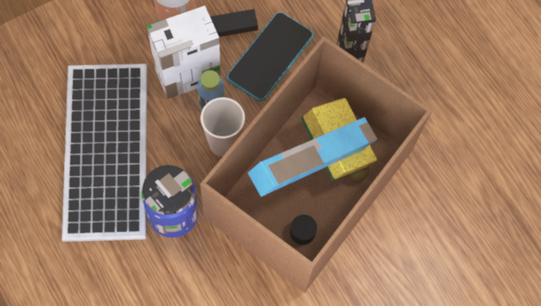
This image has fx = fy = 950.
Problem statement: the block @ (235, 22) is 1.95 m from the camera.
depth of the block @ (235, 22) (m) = 1.95
